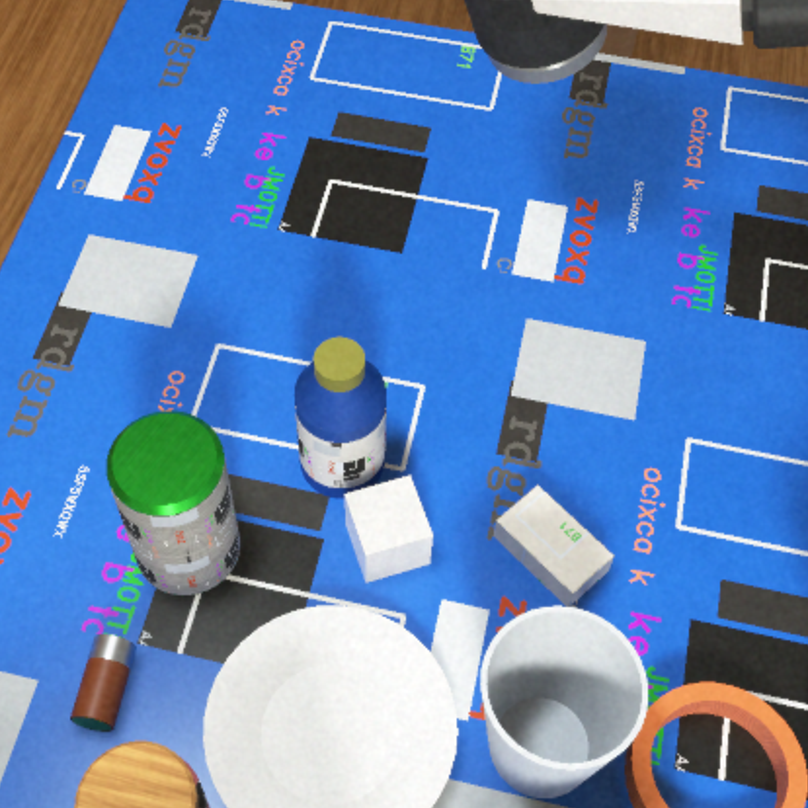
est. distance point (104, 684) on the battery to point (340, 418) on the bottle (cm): 21
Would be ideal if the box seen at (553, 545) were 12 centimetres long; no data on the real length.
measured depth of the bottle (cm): 78
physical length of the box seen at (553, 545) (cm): 7
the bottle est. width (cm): 5
